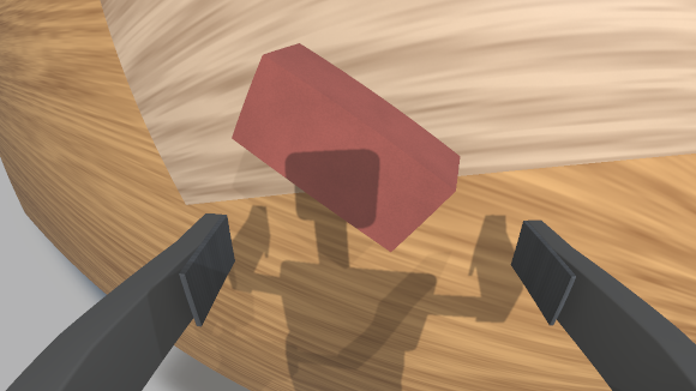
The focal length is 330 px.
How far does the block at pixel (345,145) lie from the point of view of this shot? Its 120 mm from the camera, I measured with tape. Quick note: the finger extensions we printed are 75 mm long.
120 mm

